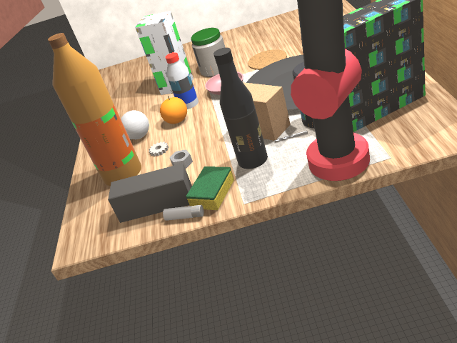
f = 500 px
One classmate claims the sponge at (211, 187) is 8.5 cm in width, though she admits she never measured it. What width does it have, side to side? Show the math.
Depth: about 90.8 cm
Endpoints: (196, 179), (225, 194)
Apparent span = sqrt((225 - 196)^2 + (194 - 179)^2) = 33 px
Physical span = depth * apparent span / focal length = 90.8 * 33 / 500 = 6.0 cm
